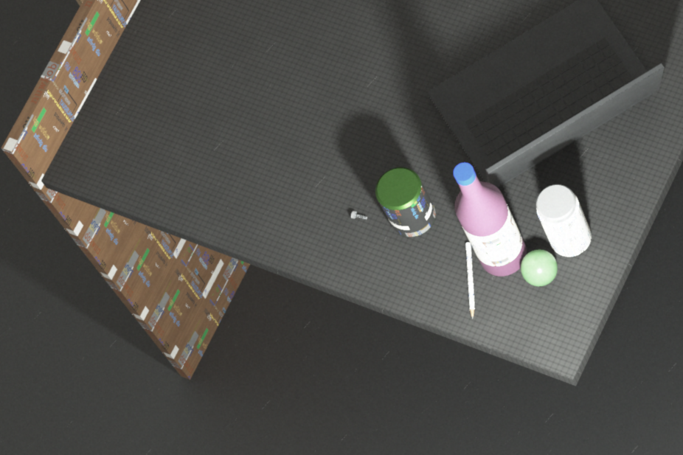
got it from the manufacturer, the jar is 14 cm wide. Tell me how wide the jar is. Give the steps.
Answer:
Physical size ≈ 14.0 cm (given)
So the width is 14.0 cm.
